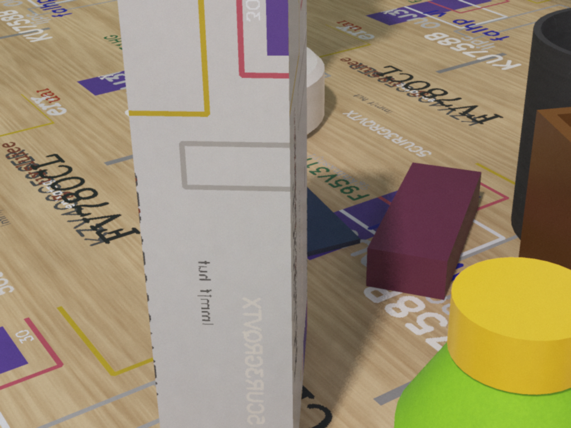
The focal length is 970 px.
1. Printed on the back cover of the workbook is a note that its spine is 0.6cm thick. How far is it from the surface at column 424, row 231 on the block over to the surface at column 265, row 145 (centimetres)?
17.5
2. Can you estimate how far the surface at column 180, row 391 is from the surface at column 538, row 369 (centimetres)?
12.6
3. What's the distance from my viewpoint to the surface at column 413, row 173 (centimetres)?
45
